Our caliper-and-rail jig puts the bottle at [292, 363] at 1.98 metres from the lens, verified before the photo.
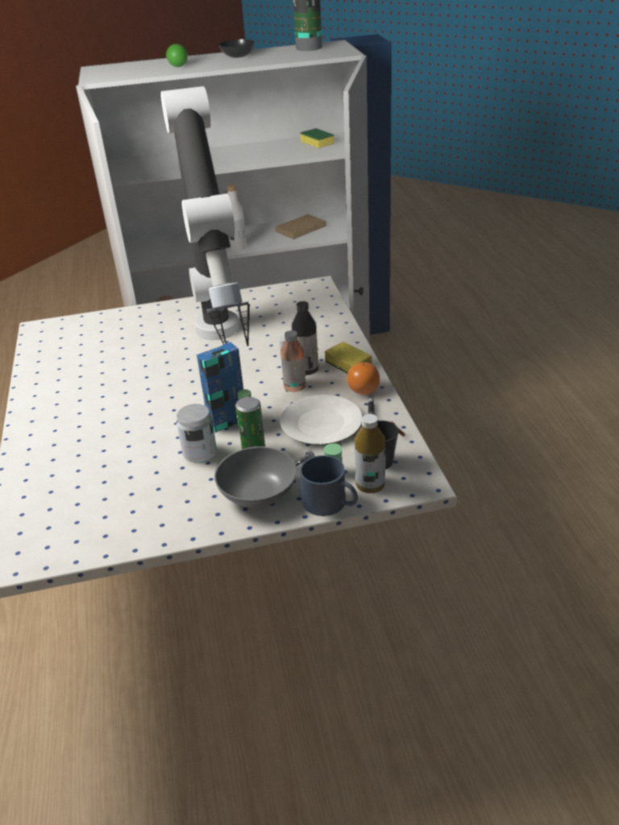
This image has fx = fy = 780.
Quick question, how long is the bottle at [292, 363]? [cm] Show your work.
Distance from the camera = 198.0 cm (from the question)
Endpoints: (290, 330), (295, 391)
Size in pixels = √((295 − 290)² + (391 − 330)²) = 61 px
Real size = distance from the camera × size in pixels ÷ focal length = 198.0 × 61 ÷ 780 = 15.5 cm
